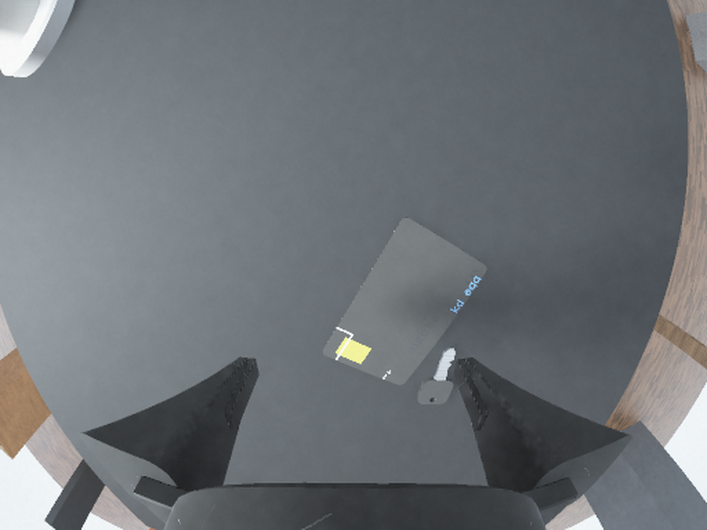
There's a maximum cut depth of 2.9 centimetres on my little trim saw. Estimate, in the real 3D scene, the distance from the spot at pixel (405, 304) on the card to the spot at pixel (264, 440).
14.6 centimetres

